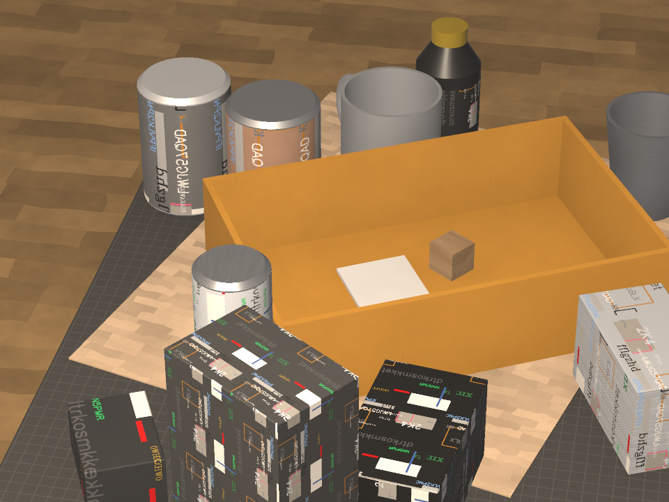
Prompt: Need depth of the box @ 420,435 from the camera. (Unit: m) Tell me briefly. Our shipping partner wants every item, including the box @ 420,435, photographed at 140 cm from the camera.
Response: The box @ 420,435 sits about 1.28 meters away.

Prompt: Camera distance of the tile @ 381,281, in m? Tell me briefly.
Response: Roughly 1.53 meters.

